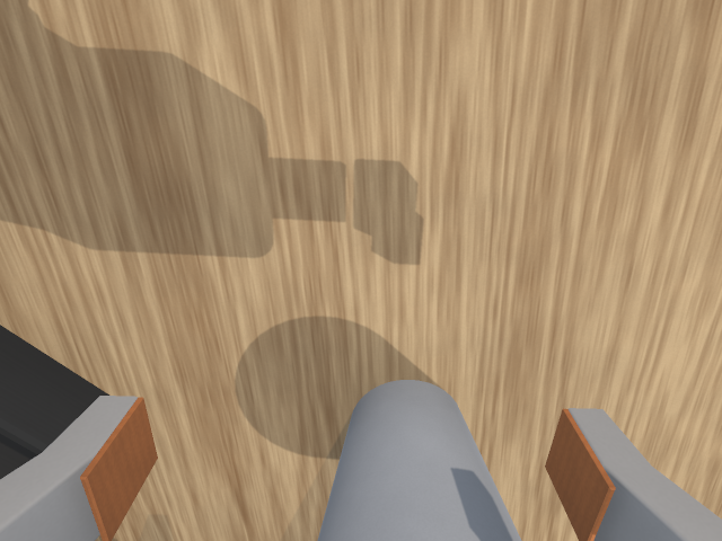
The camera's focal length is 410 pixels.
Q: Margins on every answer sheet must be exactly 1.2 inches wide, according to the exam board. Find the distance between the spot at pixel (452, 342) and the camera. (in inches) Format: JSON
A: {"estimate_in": 8.2}
